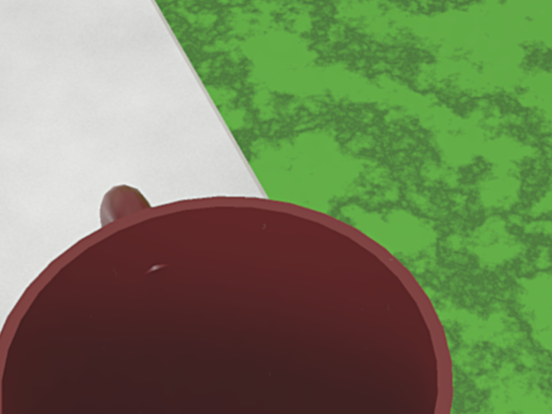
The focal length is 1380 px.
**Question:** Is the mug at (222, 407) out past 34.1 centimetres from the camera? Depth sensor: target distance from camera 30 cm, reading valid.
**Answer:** Nope.

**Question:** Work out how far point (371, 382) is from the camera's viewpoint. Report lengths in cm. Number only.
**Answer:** 27

